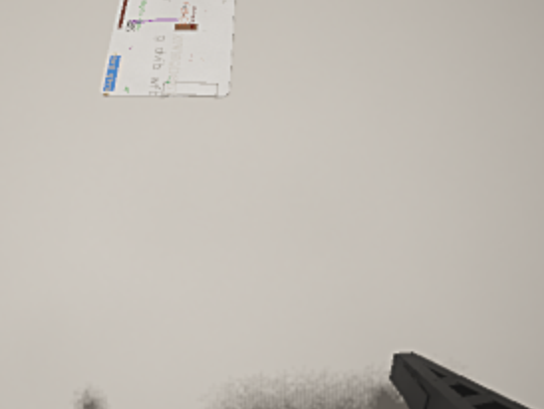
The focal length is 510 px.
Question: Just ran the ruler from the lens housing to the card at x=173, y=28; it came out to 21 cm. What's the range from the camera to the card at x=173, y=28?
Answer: 21 cm

